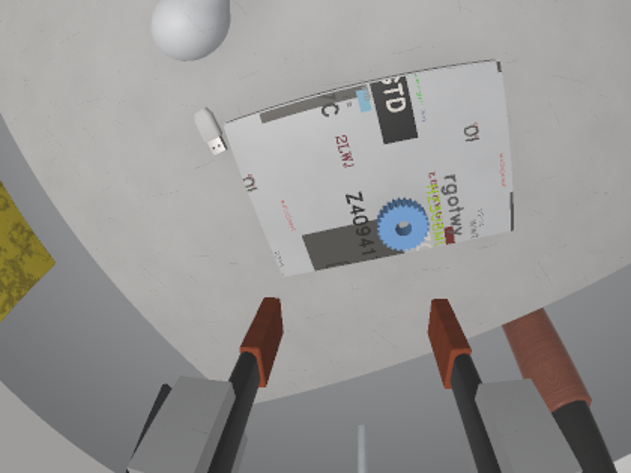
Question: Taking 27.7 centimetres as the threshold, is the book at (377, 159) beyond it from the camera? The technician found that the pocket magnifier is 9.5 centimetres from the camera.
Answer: No

